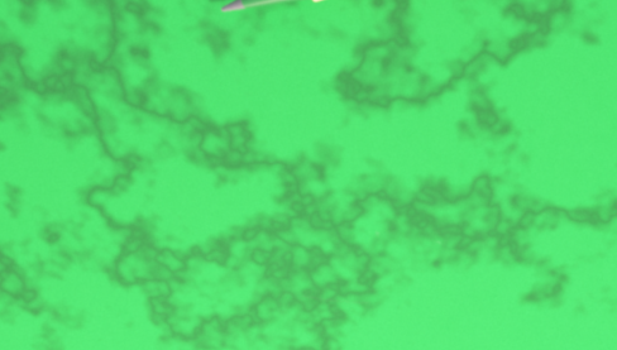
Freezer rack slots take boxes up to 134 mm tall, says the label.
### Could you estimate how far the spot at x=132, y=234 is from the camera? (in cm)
41 centimetres

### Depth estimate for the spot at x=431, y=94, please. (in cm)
35.6 centimetres

